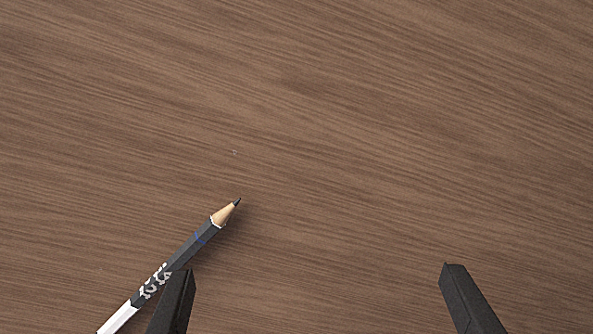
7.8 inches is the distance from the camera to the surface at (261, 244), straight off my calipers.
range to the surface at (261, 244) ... 7.8 inches
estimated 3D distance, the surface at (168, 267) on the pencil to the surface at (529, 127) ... 7 inches
